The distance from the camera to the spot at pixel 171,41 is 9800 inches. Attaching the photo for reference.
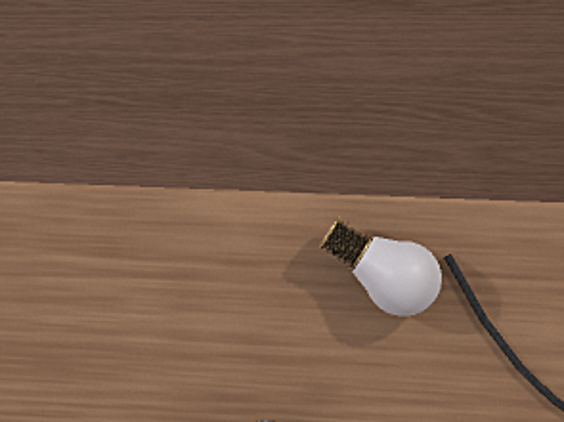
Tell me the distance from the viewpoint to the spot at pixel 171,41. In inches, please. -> That 9800 inches doesn't fit this picture. I'd estimate 50.4 inches.
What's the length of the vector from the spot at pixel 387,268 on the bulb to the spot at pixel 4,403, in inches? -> 7.1 inches
